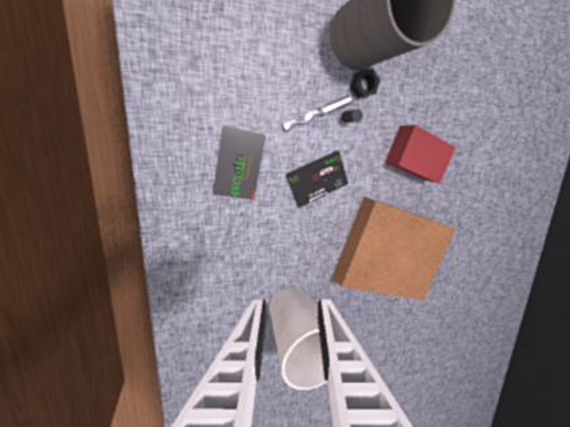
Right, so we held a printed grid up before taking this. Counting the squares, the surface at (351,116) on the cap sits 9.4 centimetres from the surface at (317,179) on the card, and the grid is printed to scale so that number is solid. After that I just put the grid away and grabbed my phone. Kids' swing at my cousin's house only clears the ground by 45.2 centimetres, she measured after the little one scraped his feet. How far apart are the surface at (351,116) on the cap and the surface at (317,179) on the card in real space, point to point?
9.4 centimetres
